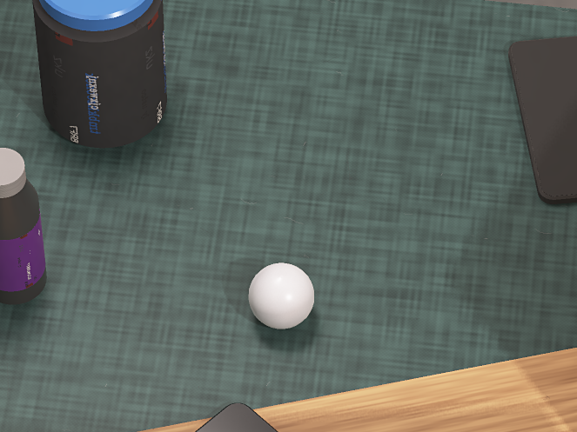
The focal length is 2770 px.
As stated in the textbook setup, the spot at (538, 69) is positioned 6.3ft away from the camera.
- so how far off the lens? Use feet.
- According to the information above, 6.3ft.
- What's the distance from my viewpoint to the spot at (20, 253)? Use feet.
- The depth is 5.8ft.
